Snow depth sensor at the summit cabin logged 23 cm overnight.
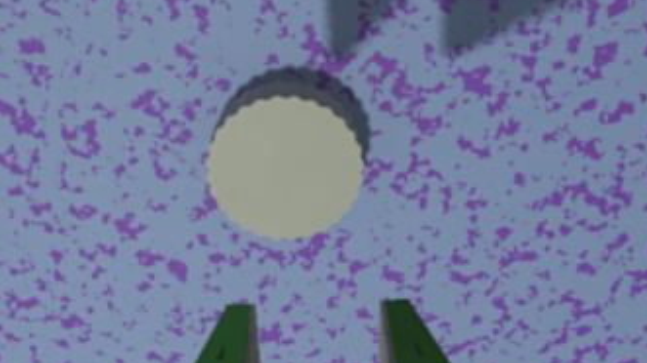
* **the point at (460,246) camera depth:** 24.2 cm
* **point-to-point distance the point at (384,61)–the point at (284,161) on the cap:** 4.1 cm
